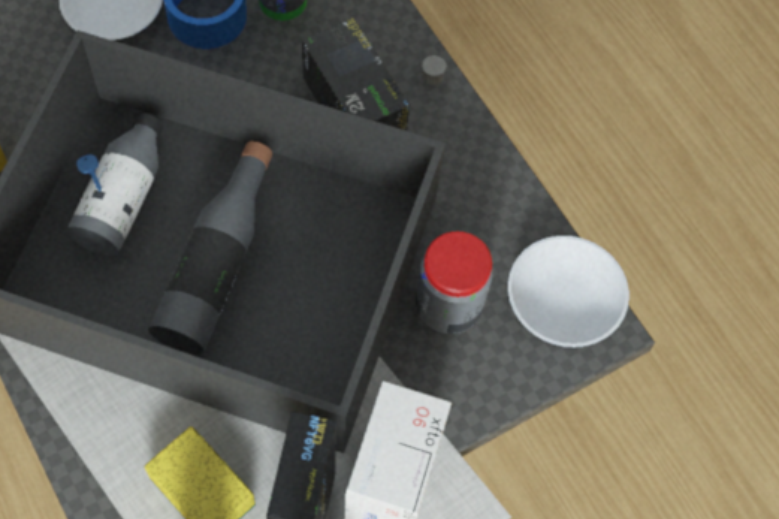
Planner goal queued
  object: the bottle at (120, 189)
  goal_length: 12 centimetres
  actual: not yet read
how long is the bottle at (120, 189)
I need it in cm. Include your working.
Depth ~ 133.2 cm
Opposite edges: (88, 249), (152, 115)
Size in pixels = sqrt((152 - 88)**2 + (249 - 115)**2) = 148 px
Focal length ~ 1260 px
True size = depth * size in pixels / focal length = 133.2 * 148 / 1260 = 15.6 cm
